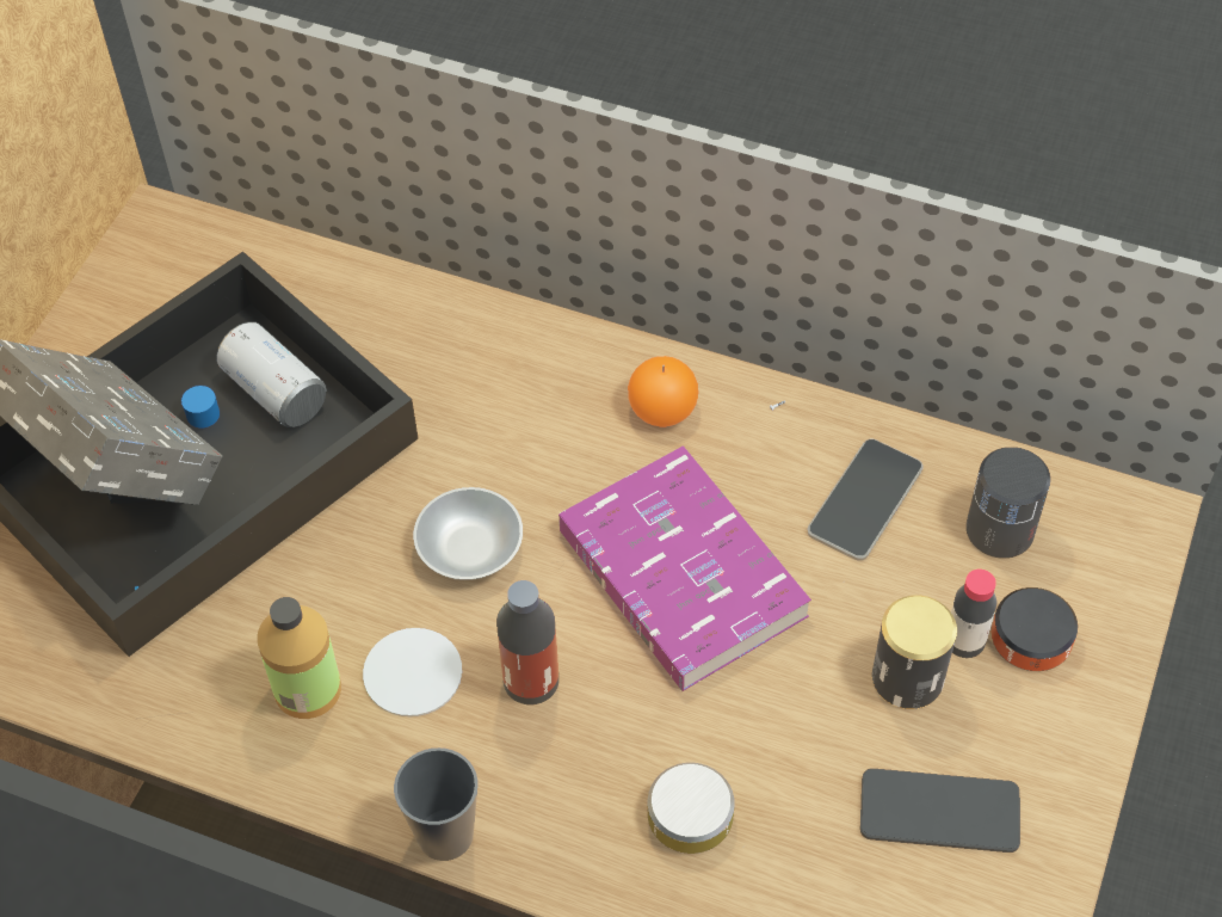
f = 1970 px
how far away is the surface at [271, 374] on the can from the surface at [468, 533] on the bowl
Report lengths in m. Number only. 0.29
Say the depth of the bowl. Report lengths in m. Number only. 2.14
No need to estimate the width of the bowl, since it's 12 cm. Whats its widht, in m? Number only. 0.12
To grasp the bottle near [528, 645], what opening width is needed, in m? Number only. 0.06
